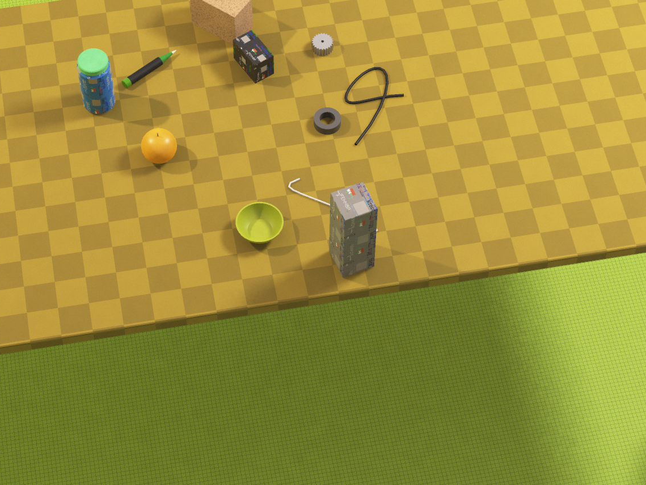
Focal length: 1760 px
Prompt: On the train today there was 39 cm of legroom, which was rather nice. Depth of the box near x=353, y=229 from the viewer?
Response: 330 cm

